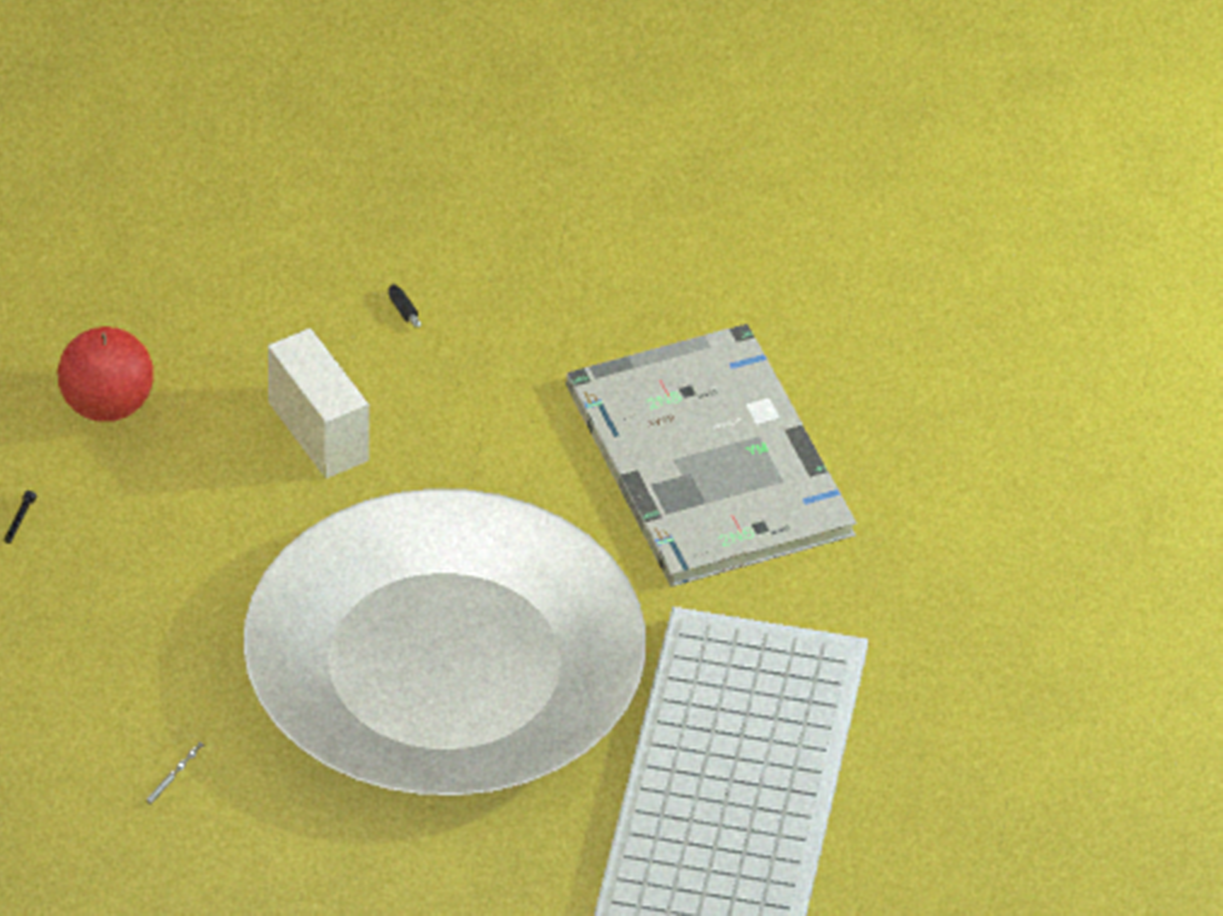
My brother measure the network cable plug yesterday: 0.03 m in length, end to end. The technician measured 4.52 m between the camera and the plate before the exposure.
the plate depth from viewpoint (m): 4.52
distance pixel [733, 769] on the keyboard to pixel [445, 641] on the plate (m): 0.2
